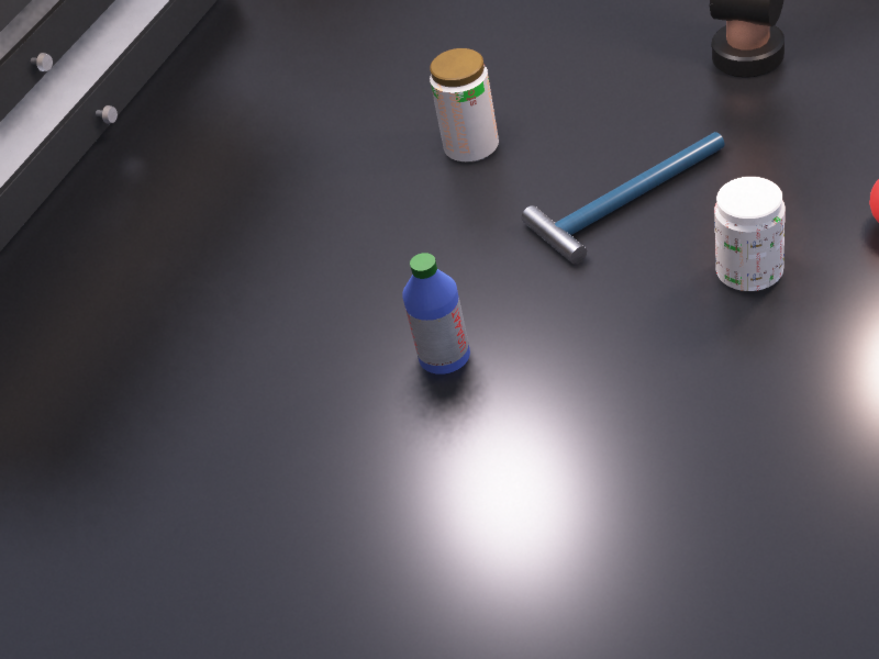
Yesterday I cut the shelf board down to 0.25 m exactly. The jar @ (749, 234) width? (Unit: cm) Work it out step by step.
Distance from the camera ≈ 162.1 cm
Opposite edges: (715, 233), (783, 233)
Apparent size = 783 − 715 = 68 px
Focal length ≈ 1350 px
True size = distance from the camera × apparent size ÷ focal length = 162.1 × 68 ÷ 1350 = 8.2 cm
